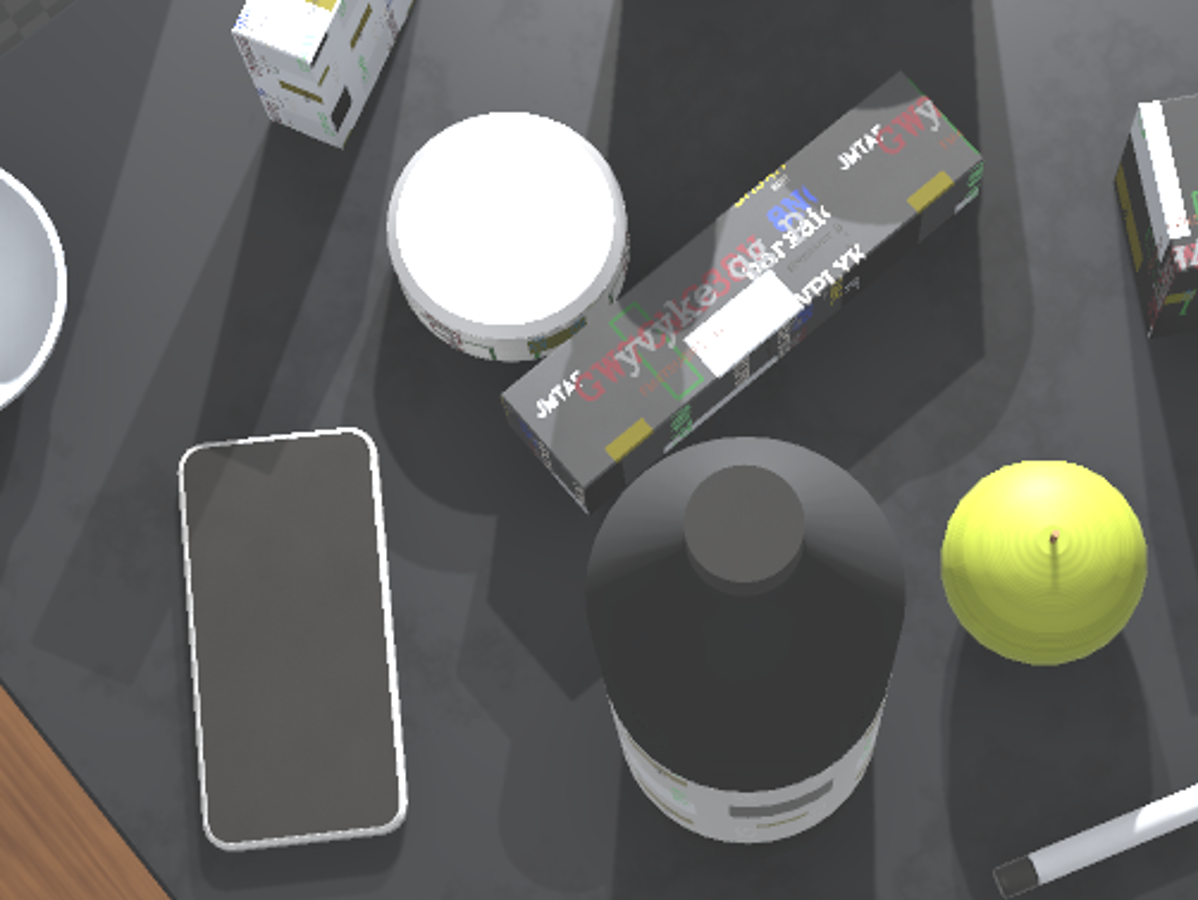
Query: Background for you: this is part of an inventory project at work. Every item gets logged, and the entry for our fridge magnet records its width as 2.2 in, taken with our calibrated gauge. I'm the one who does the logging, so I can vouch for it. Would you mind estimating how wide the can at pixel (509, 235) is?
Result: ~3.4 in
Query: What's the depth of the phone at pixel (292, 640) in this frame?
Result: ~40.2 in
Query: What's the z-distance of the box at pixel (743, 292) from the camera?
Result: ~40.1 in
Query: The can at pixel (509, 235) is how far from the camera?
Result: ~40.4 in
